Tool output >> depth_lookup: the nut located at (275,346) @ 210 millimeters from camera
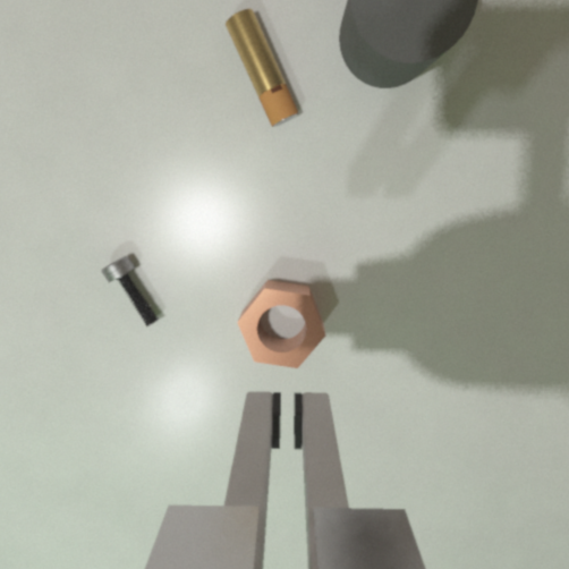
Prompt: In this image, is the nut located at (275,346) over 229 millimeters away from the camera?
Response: No

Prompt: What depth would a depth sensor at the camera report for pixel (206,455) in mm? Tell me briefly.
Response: Measured from the camera, pixel (206,455) is 235 millimeters away.

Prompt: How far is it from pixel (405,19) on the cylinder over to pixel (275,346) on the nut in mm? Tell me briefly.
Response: From pixel (405,19) on the cylinder to pixel (275,346) on the nut it is 133 millimeters.

